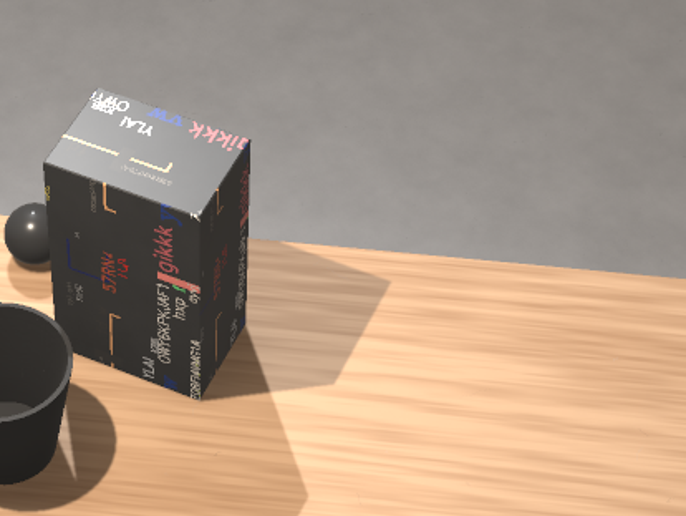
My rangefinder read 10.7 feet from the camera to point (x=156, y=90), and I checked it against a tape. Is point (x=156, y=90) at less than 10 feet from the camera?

nope

